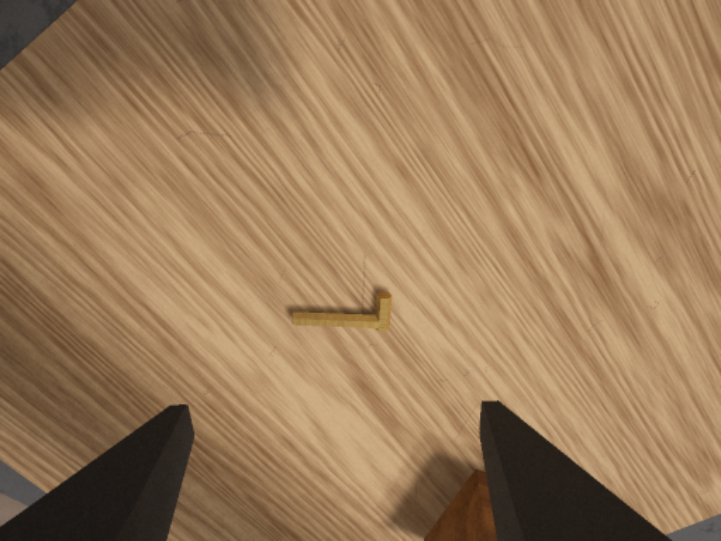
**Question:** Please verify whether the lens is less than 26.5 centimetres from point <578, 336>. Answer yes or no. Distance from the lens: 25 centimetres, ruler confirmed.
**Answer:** yes

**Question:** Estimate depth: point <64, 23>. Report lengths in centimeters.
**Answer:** 19.2

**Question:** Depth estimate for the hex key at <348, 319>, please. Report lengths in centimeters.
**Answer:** 24.1

